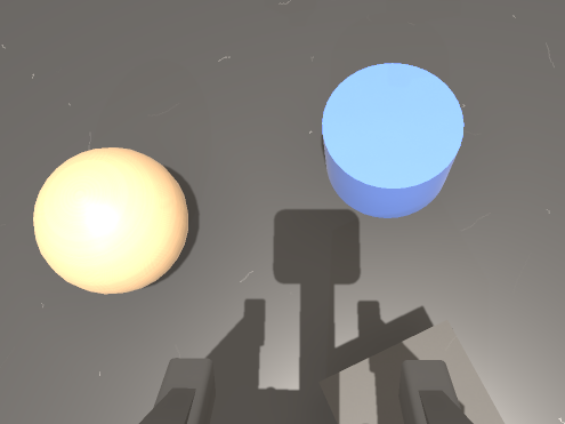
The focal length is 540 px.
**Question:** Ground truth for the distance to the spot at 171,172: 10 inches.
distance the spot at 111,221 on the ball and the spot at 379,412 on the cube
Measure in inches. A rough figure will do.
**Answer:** 4 inches

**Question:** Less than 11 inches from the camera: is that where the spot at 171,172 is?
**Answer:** Yes

